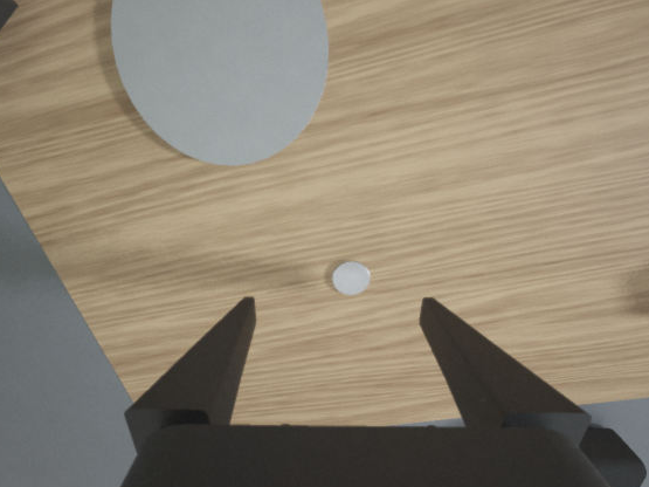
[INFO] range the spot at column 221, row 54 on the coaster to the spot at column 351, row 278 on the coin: 11.4 cm
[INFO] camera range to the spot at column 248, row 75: 12.1 cm
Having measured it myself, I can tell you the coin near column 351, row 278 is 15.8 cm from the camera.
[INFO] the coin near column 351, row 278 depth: 15.8 cm
